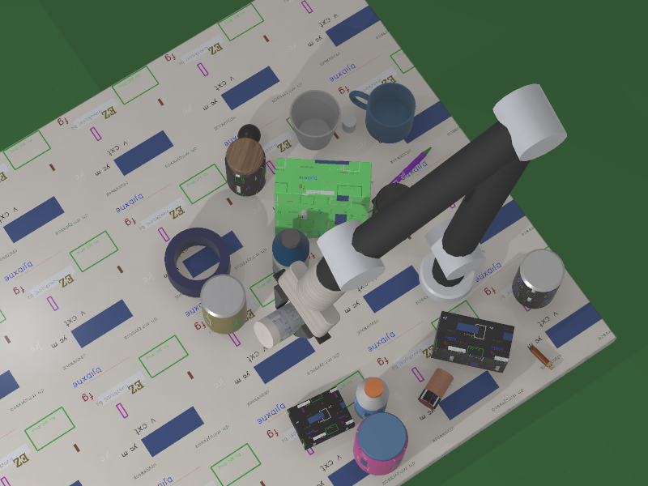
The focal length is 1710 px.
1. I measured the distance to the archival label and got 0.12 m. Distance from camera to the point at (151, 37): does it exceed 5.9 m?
No
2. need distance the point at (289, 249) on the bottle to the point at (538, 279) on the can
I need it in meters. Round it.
Around 0.4 m
